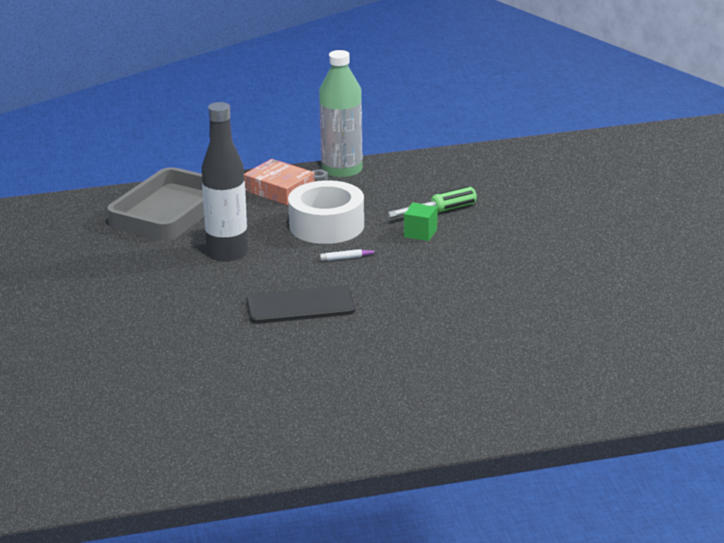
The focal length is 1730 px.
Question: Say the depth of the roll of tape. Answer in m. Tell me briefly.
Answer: The z-distance from the camera to the roll of tape is 2.53 meters.

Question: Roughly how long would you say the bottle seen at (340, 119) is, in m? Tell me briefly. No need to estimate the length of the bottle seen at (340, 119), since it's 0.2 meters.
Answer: Along its longest axis, the bottle seen at (340, 119) measures 0.2 meters.

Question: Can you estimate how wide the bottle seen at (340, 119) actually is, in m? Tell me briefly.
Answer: Edge to edge, the bottle seen at (340, 119) spans 0.06 meters.

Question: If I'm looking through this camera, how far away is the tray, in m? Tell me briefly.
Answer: The tray sits 2.62 meters from the camera.

